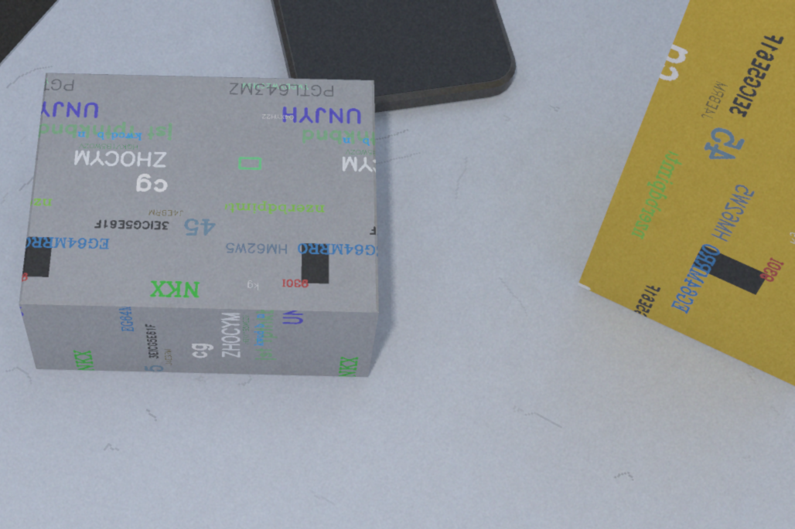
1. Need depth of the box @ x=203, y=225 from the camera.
434 mm
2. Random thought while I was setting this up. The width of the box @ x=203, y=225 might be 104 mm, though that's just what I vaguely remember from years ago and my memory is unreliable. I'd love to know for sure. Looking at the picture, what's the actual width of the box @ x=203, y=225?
102 mm
